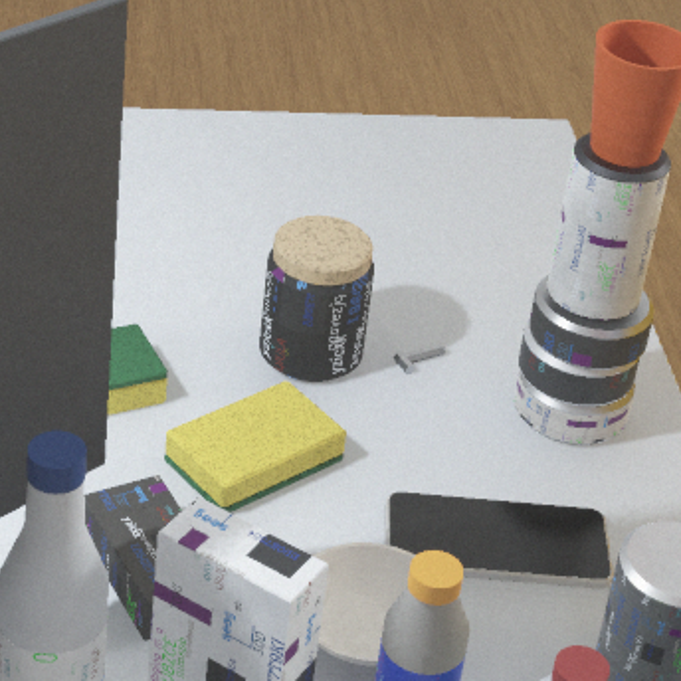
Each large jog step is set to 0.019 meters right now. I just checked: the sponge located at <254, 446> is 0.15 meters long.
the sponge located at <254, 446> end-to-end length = 0.15 meters
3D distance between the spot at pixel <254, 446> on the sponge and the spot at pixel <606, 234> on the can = 0.38 meters
